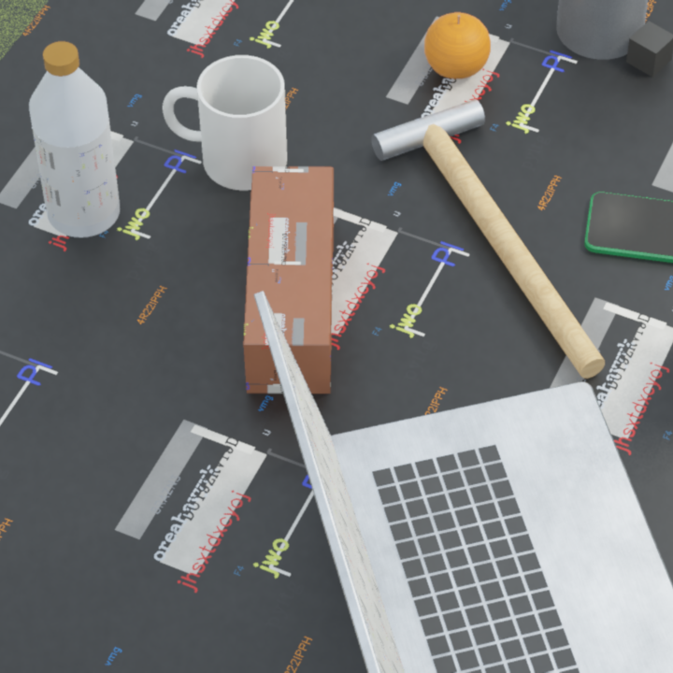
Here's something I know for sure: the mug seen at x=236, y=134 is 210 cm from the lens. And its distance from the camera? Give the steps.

Distance = 210.0 cm (given)
There's nothing to calculate: the depth is 210.0 cm.
